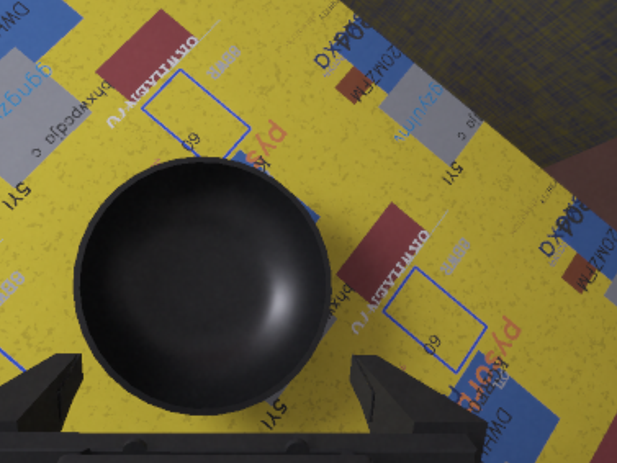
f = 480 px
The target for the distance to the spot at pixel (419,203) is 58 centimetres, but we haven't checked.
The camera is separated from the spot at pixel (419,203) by 30 centimetres.
